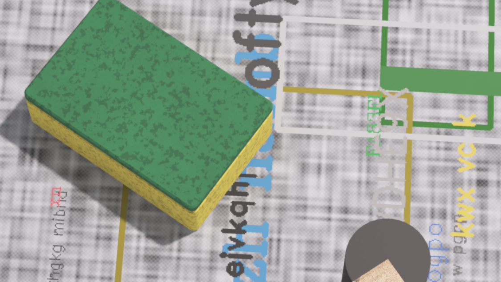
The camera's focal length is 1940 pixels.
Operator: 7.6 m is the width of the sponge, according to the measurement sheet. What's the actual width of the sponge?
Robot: 7.6 m can't be right. It looks like about 7.6 cm.
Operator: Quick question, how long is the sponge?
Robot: Around 11.2 cm
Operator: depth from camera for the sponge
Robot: Around 96.8 cm
